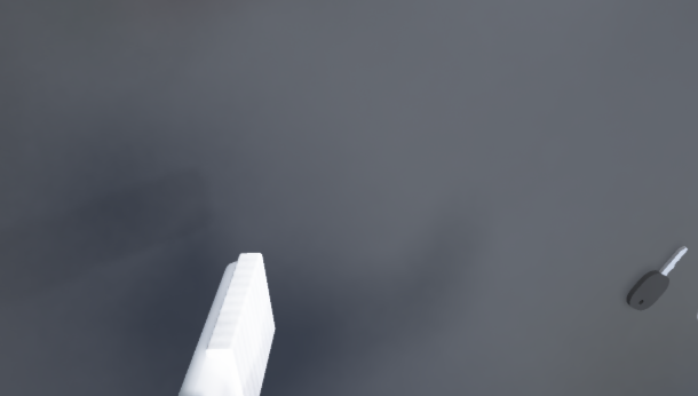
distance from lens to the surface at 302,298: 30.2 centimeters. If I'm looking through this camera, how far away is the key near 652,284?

41 centimeters

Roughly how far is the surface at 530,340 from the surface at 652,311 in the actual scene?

11.2 centimeters

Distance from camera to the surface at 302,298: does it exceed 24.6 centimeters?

yes

